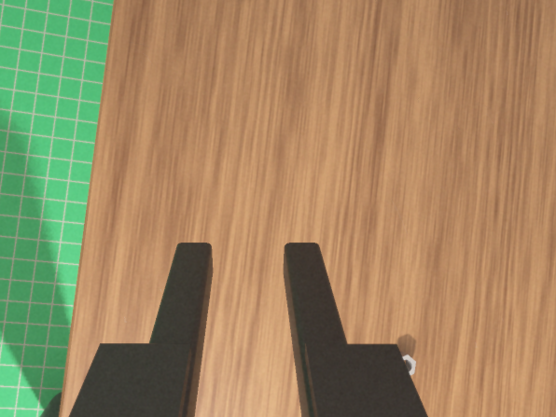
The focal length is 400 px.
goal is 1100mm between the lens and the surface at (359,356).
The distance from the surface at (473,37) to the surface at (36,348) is 992mm.
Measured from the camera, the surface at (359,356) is 103mm away.
